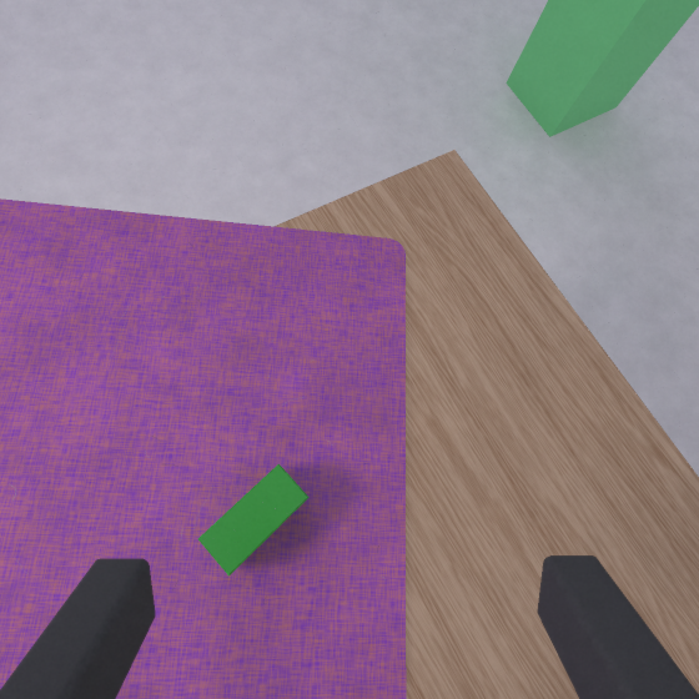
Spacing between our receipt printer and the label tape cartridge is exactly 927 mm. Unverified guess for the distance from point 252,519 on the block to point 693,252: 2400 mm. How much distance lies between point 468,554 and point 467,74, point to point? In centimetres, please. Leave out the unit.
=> 156.3
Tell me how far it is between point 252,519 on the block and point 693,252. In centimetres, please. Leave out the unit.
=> 156.8
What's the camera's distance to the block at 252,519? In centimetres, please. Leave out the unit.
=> 31.7
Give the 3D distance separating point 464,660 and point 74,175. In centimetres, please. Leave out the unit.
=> 136.1
